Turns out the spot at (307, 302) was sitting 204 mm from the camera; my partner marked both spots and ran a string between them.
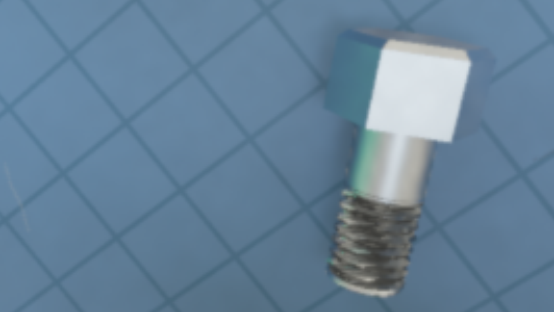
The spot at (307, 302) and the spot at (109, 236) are 54 mm apart.
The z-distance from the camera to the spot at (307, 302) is 204 mm.
